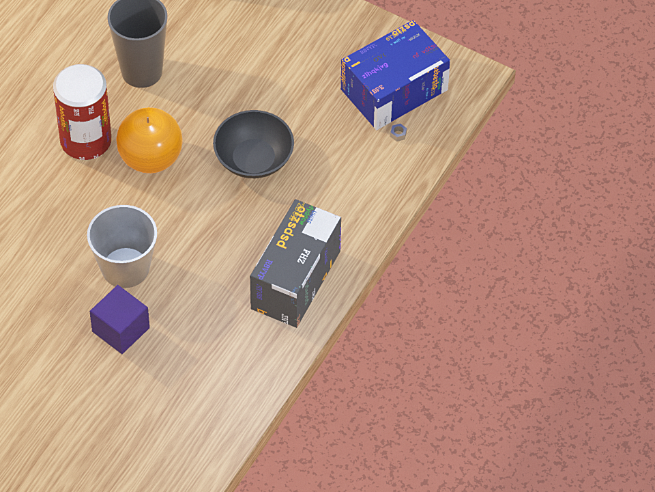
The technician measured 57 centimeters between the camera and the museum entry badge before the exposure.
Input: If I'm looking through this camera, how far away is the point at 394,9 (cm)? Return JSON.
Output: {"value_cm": 468}
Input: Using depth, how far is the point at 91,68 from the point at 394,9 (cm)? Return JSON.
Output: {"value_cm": 147}
